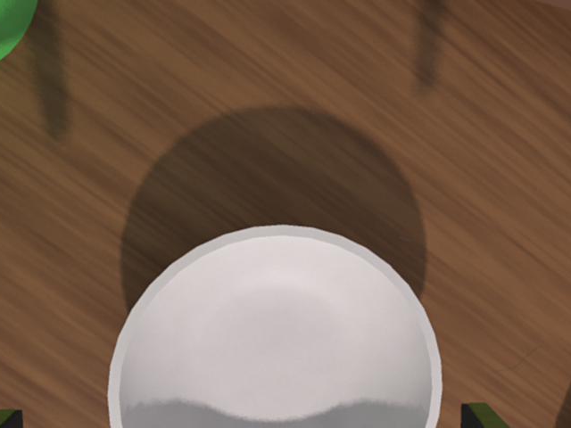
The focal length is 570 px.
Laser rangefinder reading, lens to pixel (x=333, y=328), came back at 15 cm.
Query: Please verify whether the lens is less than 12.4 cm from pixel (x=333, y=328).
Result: No
